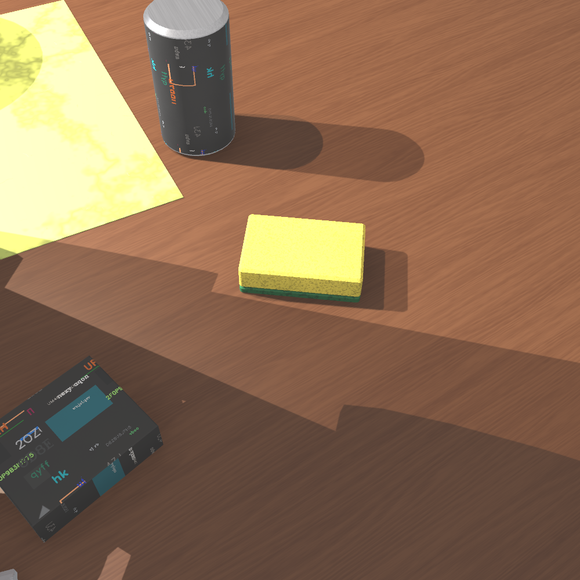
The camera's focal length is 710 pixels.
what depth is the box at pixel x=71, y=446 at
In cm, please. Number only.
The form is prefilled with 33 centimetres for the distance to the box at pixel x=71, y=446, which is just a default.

42.1

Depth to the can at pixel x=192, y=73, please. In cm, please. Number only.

55.4

